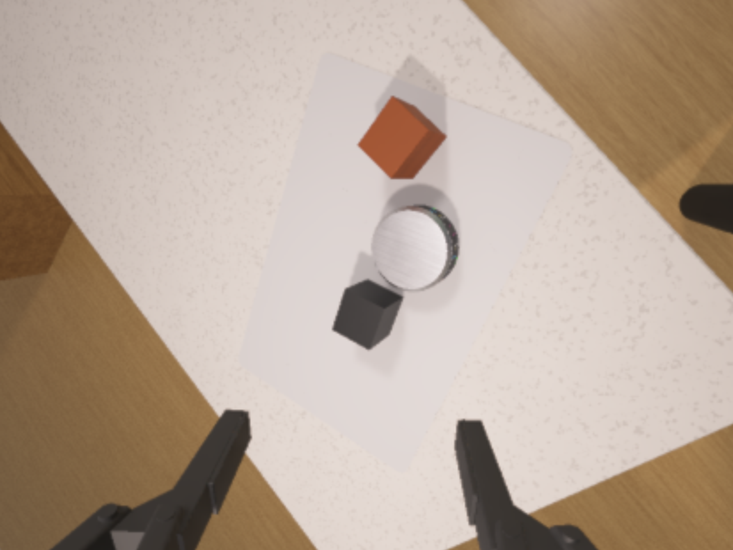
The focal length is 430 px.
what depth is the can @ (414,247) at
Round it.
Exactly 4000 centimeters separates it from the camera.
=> 4000 centimeters can't be right. It looks like about 42 centimeters.
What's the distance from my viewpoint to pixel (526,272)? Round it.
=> 41 centimeters.
